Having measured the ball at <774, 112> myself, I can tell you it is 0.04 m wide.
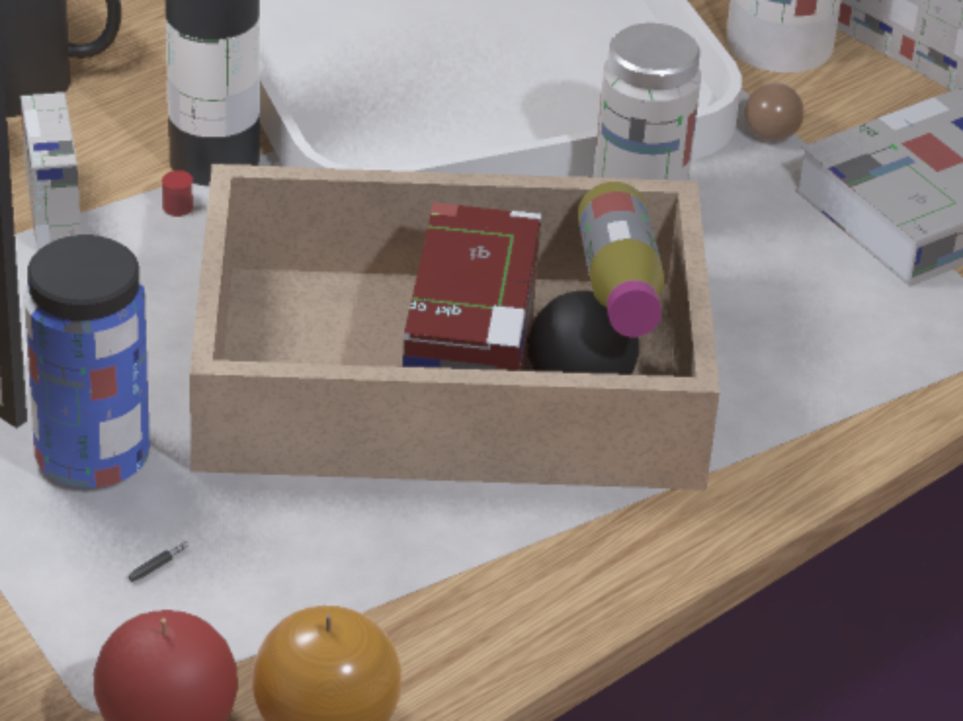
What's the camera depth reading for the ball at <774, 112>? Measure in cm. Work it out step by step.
Actual size = 4.0 cm (given)
Opposite edges: (753, 132), (794, 92)
Apparent size = √((794 − 753)² + (132 − 92)²) = 57 px
Focal length ≈ 2880 px
Distance from the camera = focal length × actual size / apparent size = 2880 × 4.0 / 57 = 202.1 cm
